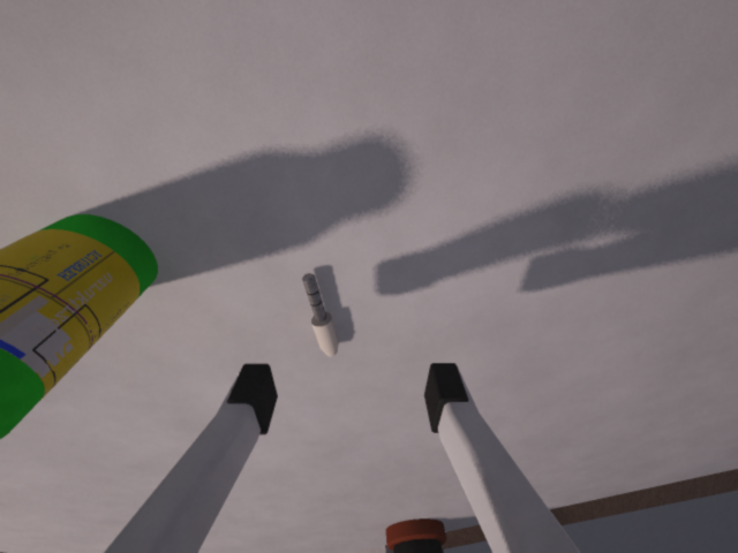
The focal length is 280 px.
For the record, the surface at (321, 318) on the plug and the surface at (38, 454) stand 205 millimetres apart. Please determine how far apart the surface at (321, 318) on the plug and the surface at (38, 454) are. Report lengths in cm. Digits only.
20.5
